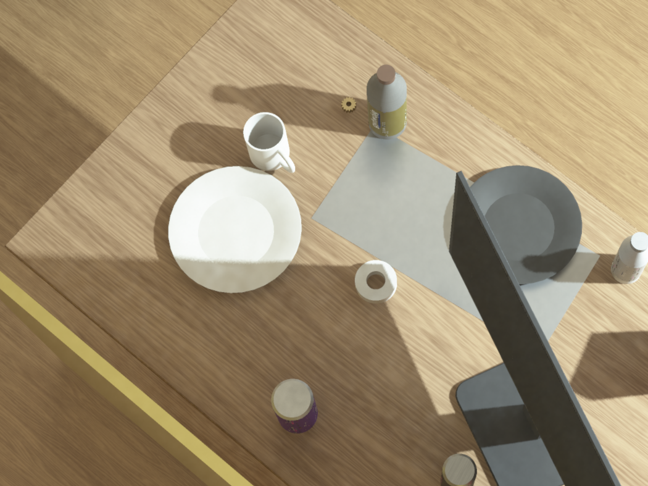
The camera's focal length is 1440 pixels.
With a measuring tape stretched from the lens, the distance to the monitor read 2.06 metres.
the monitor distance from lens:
2.06 metres
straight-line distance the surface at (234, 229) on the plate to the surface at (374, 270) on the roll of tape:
0.25 metres
